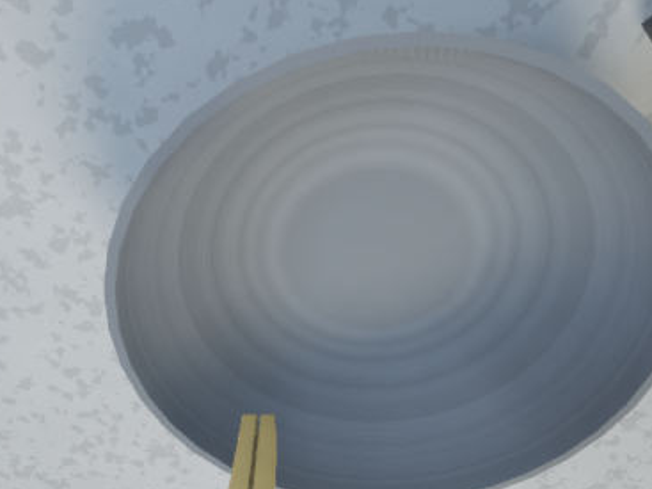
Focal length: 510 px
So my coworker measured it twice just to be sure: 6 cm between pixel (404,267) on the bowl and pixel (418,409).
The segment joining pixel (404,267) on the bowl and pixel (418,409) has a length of 6 cm.
